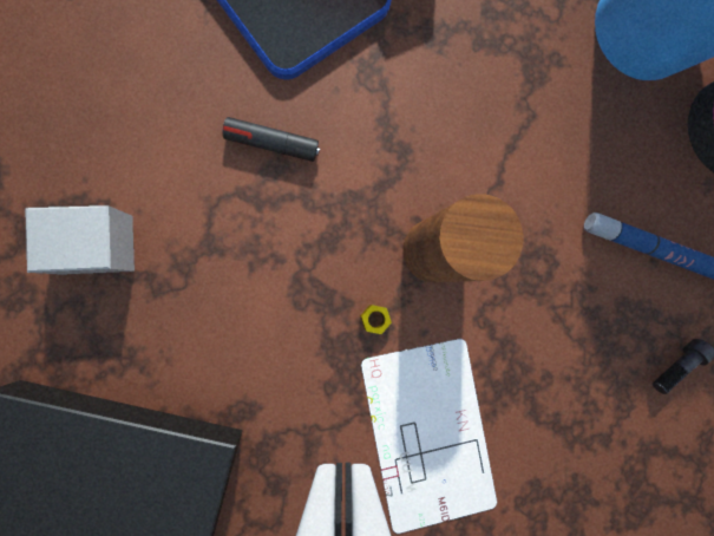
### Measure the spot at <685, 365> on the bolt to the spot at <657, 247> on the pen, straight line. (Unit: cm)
That's roughly 6.2 centimetres.

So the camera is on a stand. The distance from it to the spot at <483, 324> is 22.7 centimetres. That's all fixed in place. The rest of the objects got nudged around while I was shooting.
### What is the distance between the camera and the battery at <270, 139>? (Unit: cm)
The depth is 20.7 centimetres.

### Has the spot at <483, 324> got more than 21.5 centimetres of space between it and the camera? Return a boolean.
True

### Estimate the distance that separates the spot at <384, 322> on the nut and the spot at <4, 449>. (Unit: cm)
It comes to 17.1 centimetres.

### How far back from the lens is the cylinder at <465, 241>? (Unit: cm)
The camera is 16.4 centimetres from the cylinder at <465, 241>.

